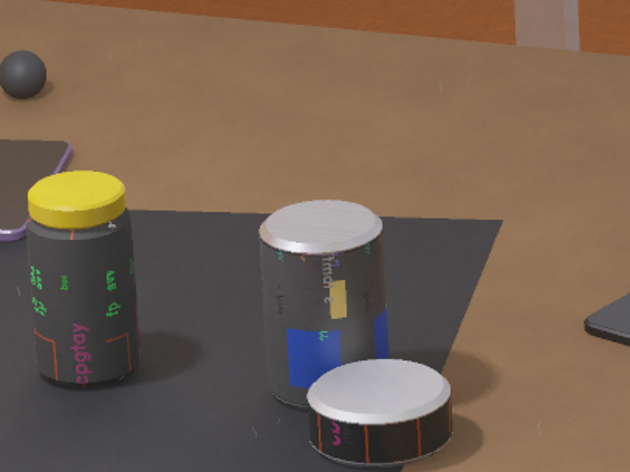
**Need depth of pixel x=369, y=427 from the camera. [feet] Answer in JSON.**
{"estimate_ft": 11.3}

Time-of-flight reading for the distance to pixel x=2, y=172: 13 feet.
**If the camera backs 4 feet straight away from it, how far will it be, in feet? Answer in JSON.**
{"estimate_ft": 17}

